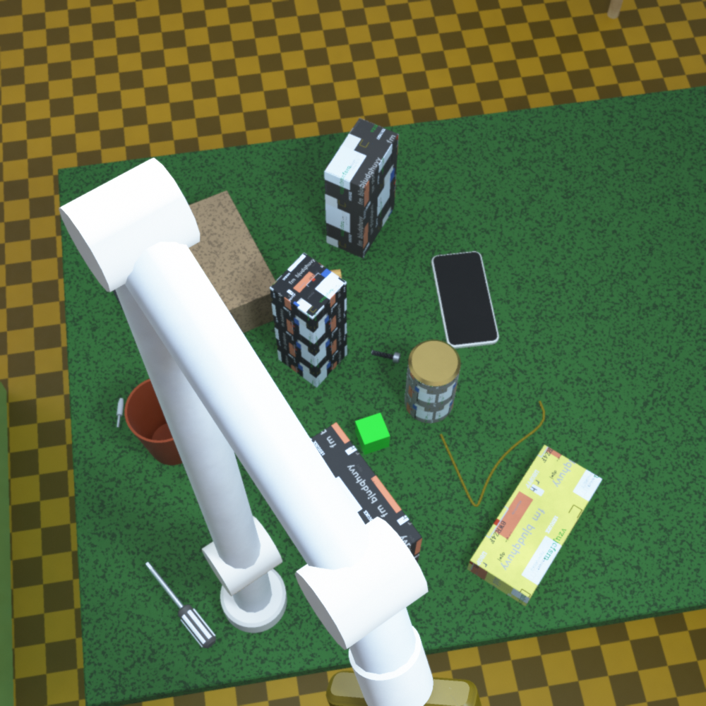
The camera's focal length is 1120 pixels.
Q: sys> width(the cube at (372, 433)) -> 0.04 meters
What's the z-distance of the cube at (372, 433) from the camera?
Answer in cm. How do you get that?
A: True span ~ 4.0 cm (your figure)
Endpoints: (358, 438), (386, 428)
Apparent span = sqrt((386 - 358)**2 + (438 - 428)**2) = 30 px
Depth = focal length * true span / apparent span = 1120 * 4.0 / 30 = 149.3 cm
